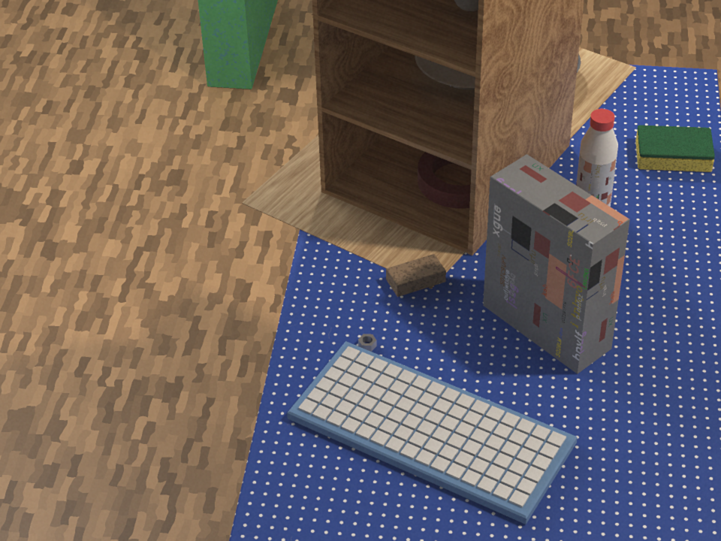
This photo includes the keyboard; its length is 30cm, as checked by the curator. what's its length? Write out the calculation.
Real size = 30.0 cm (as stated)
So the length is 30.0 cm.
